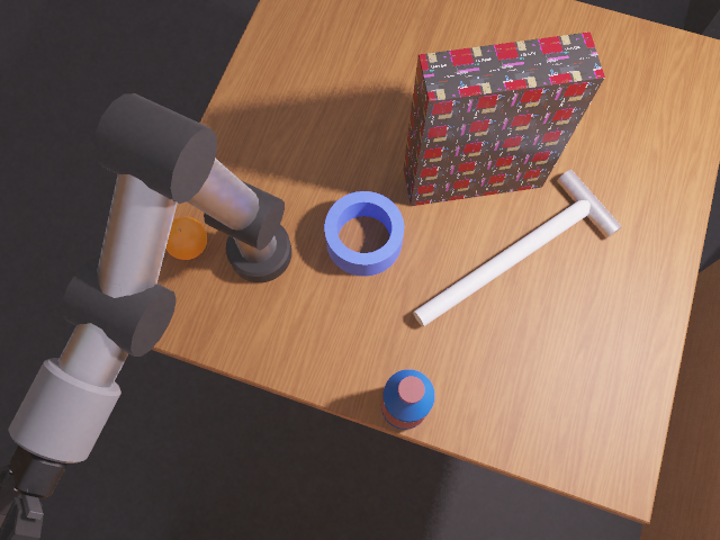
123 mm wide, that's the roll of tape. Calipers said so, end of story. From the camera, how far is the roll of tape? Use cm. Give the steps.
True size ~ 12.3 cm (your figure)
Opposite edges: (325, 234), (403, 234)
Apparent size = 403 - 325 = 78 px
Focal length ~ 680 px
Depth = focal length * true size / apparent size = 680 * 12.3 / 78 = 107.2 cm
